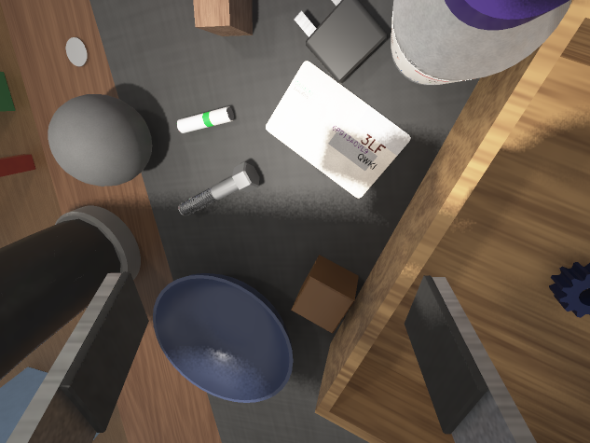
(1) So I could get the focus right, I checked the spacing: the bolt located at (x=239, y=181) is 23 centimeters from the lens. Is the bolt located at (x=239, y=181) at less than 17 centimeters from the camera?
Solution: No
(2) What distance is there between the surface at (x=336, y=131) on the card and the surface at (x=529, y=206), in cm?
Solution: Approx. 13 centimeters
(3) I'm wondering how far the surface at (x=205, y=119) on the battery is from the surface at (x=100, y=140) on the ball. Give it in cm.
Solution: Approx. 7 centimeters
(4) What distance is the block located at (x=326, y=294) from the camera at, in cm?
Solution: Approx. 23 centimeters
